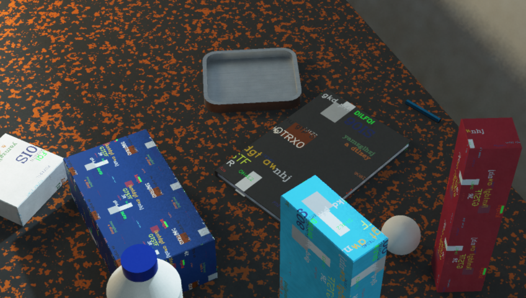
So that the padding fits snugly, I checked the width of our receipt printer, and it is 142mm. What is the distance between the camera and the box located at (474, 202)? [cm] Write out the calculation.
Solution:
Actual size: about 5.6 cm
Edges: (444, 198), (503, 210)
Apparent size = sqrt((503 - 444)^2 + (210 - 198)^2) = 60 px
Focal length: about 890 px
Distance from the camera = focal length * actual size / apparent size = 890 * 5.6 / 60 = 83.1 cm
